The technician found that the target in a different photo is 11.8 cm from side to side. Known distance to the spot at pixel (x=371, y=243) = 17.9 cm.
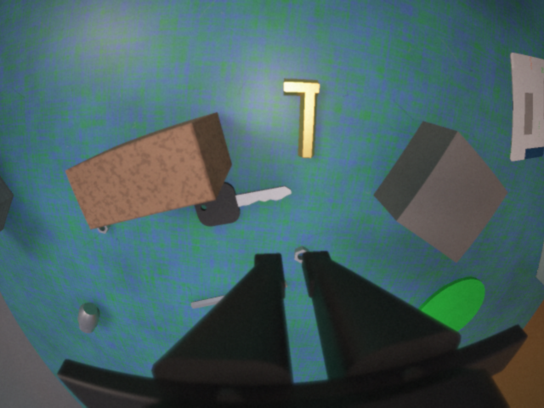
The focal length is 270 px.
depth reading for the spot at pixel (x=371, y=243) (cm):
17.9
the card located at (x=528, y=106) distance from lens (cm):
13.3
